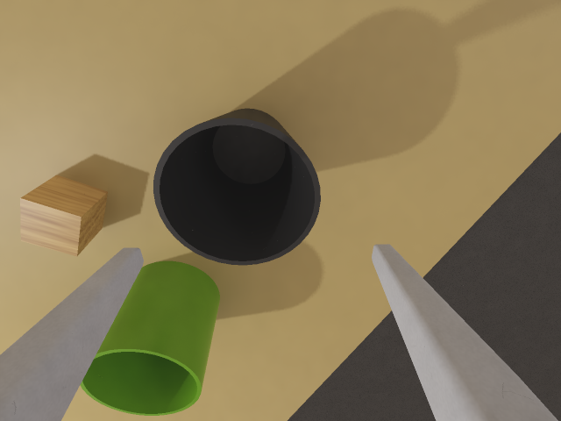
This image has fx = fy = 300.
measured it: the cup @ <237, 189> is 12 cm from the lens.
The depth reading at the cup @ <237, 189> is 12 cm.
